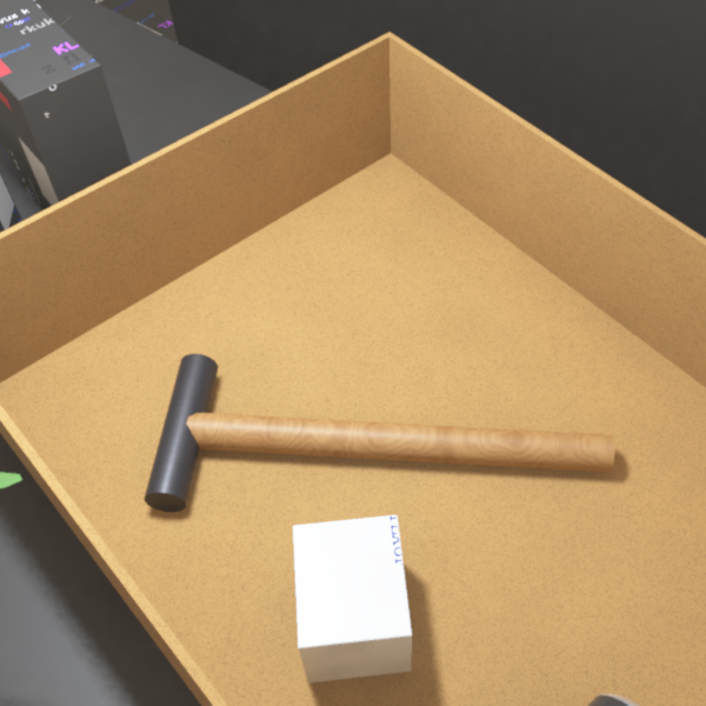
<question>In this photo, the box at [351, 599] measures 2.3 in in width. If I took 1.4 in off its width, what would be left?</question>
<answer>It works out to 0.9 in.</answer>
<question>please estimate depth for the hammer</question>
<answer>That's 23.2 in.</answer>
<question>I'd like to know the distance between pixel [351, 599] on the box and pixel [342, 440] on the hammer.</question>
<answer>It comes to 5 in.</answer>
